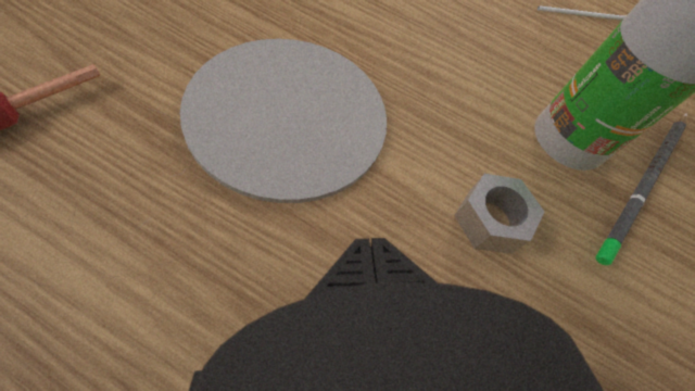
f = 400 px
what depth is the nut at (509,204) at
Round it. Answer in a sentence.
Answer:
It's about 8 inches away.
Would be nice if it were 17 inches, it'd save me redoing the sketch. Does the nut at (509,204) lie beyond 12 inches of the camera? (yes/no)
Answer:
no
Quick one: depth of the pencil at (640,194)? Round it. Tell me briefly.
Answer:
Close to 8 inches.
